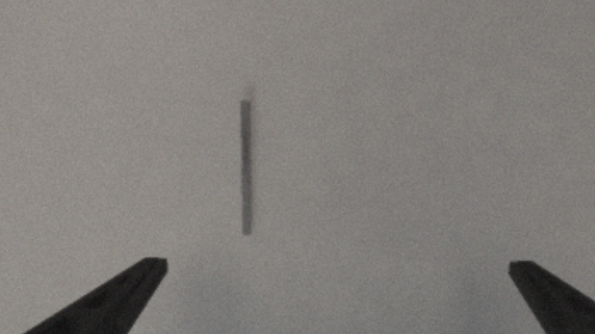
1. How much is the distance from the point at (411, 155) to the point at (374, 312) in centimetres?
6.6 cm
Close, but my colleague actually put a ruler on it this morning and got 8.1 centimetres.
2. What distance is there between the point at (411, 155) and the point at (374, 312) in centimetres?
8.1 cm
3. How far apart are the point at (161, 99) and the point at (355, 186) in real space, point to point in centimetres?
9.5 cm
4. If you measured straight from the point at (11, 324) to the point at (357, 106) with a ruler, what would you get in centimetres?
20.1 cm
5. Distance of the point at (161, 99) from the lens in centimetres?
21.9 cm
